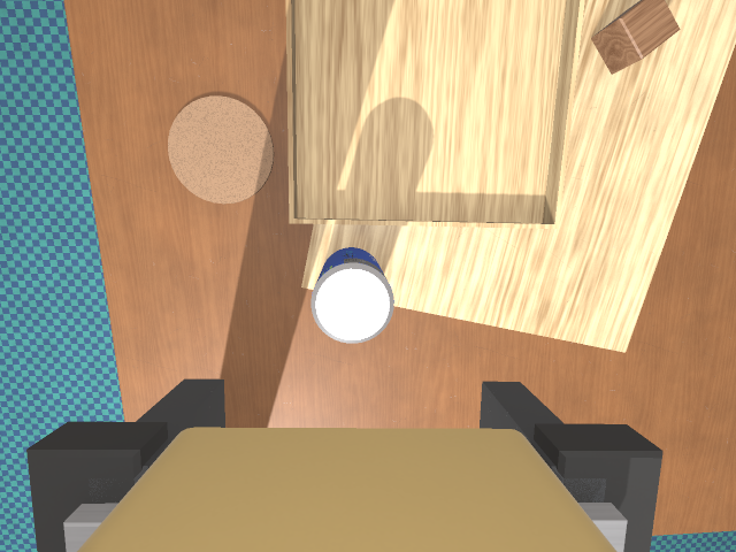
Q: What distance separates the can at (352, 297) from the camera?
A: 28.9 centimetres
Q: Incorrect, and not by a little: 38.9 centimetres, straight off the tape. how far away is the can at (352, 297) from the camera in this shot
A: 38.9 centimetres
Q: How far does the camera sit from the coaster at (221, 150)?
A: 50.6 centimetres
